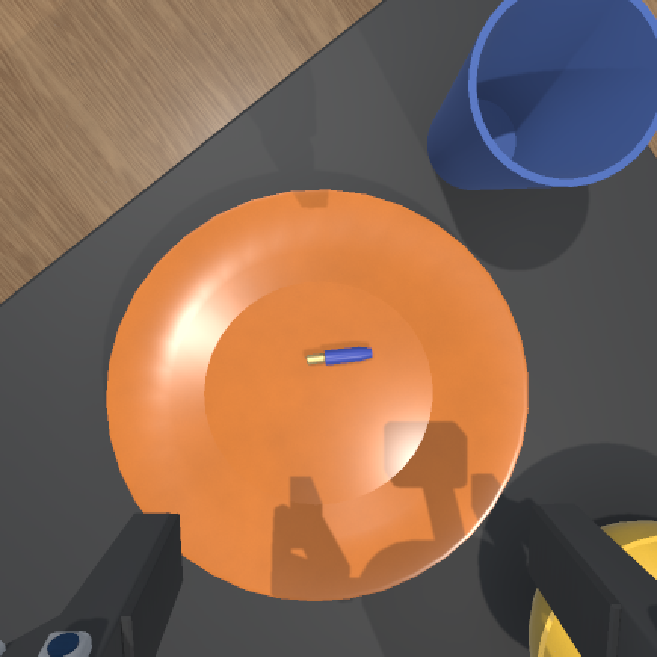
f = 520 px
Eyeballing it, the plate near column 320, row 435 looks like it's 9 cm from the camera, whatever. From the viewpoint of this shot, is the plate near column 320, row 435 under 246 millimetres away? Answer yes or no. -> No.
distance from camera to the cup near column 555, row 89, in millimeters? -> Roughly 250 millimetres.
